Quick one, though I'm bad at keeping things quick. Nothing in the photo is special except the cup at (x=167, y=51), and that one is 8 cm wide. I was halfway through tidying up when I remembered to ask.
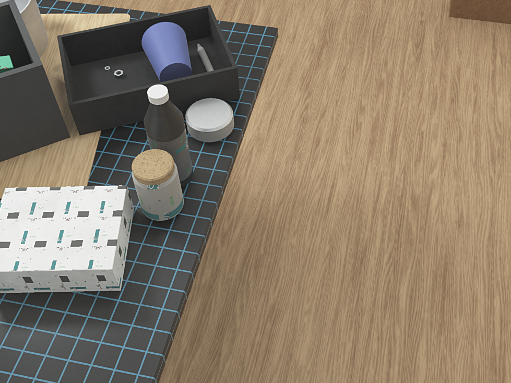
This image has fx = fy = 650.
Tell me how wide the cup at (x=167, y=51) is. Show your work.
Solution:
True size = 8.0 cm (as stated)
So the width is 8.0 cm.
